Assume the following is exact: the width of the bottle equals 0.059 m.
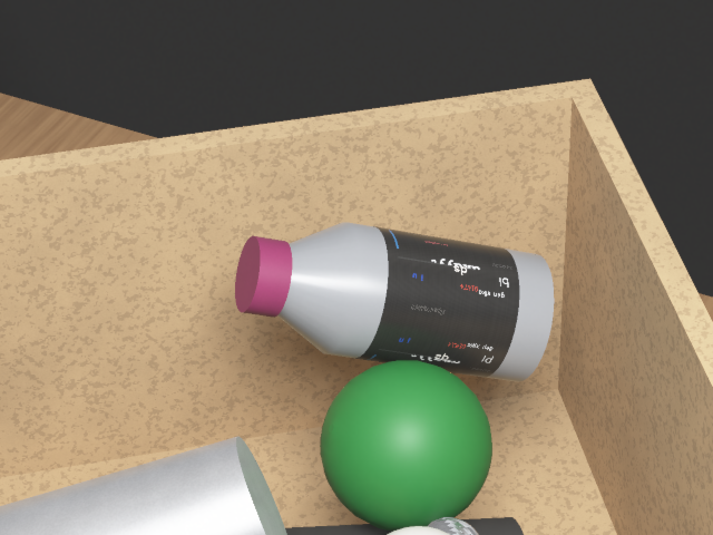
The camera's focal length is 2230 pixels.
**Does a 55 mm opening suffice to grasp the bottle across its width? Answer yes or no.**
no

